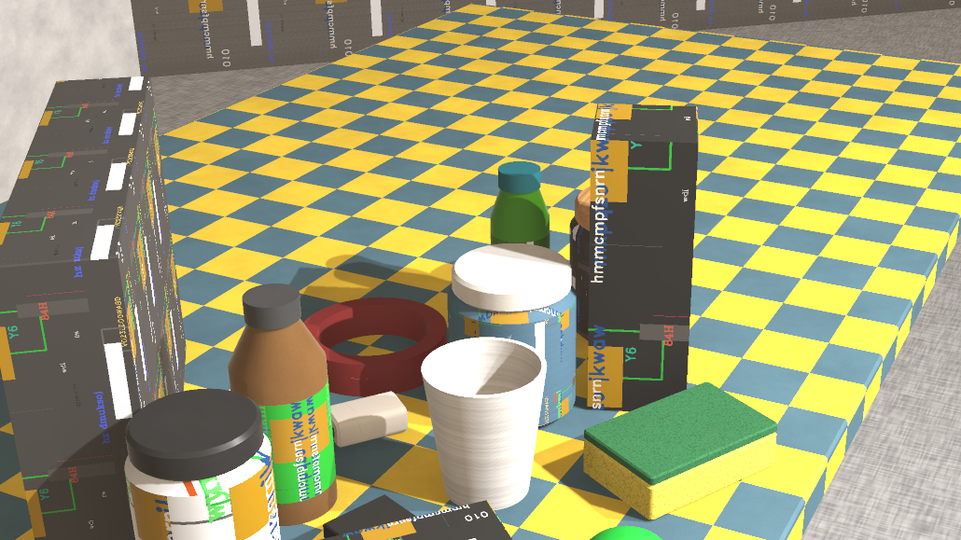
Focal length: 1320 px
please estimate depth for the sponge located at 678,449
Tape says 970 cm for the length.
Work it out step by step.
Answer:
970 cm can't be right, so I'll go by the picture.
Real span ≈ 10.7 cm
Edges: (599, 482), (764, 416)
Apparent span = √((764 − 599)² + (482 − 416)²) = 178 px
Distance from the camera = focal length × real span ÷ apparent span = 1320 × 10.7 ÷ 178 = 79.3 cm
